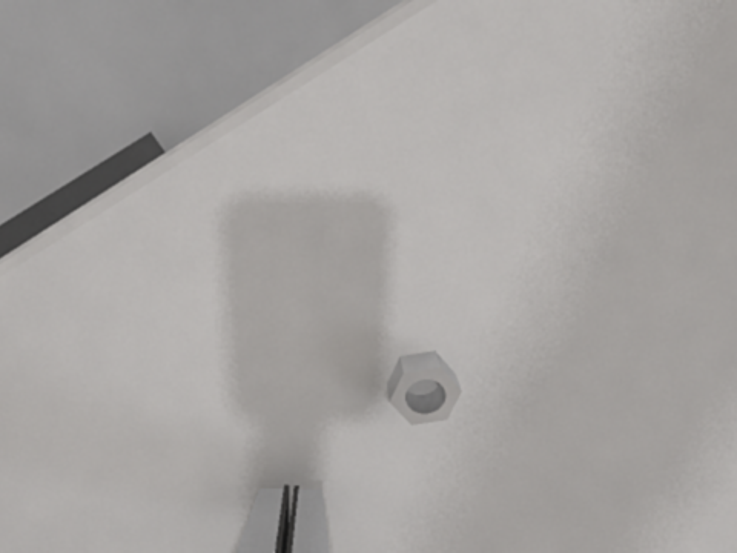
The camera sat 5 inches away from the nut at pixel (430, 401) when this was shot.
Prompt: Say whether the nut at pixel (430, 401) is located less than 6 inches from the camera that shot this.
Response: yes

